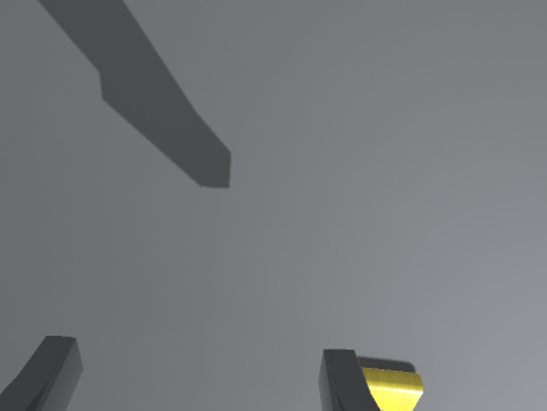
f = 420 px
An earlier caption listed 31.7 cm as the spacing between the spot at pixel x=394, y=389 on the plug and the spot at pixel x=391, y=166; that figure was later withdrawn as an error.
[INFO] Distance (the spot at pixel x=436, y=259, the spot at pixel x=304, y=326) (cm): 7.1
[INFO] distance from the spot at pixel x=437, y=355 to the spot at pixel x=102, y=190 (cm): 18.5
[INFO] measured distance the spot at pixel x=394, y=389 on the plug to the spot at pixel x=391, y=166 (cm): 12.5
